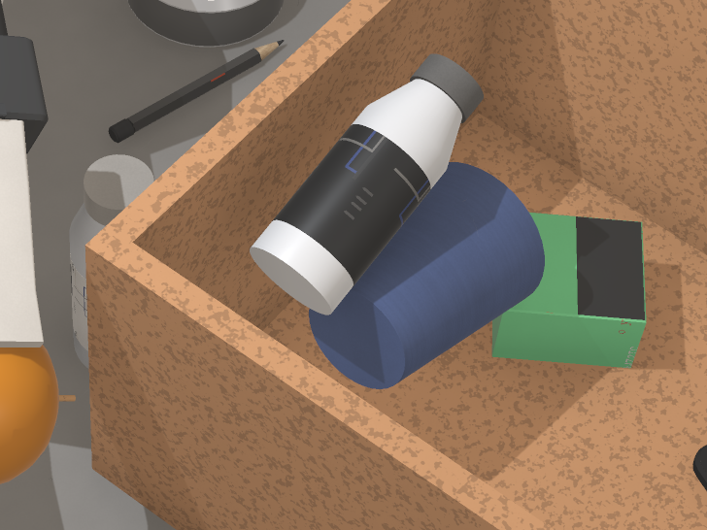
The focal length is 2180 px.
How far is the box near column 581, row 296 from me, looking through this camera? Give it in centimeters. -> 101.3 centimetres.
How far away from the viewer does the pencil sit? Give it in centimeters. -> 110.7 centimetres.
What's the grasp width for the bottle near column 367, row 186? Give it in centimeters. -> 4.3 centimetres.
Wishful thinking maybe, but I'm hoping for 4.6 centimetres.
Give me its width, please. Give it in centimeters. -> 4.3 centimetres.
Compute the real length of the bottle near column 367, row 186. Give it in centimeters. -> 12.1 centimetres.
